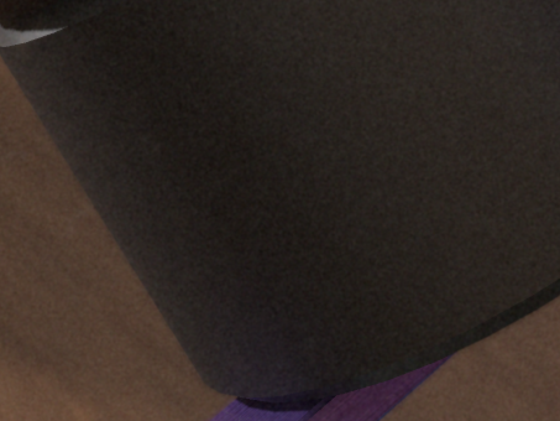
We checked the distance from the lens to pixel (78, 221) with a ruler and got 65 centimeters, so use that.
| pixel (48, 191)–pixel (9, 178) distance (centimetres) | 1.3 |
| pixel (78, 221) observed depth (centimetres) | 65 |
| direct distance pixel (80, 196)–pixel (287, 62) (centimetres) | 45.4 |
